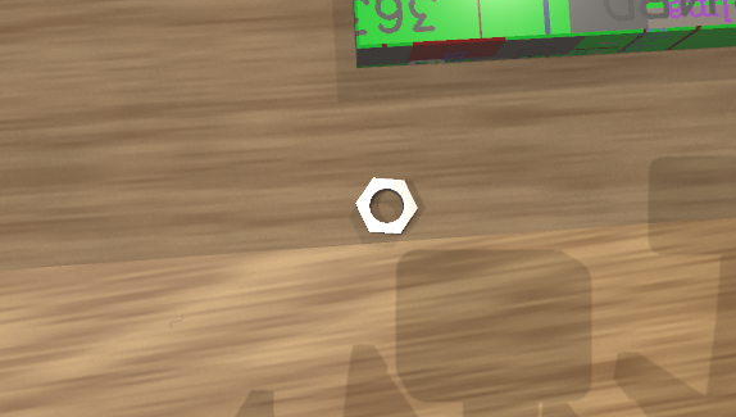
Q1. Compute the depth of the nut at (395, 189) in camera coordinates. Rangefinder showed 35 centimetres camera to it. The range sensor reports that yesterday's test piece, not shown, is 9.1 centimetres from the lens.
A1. 35 centimetres

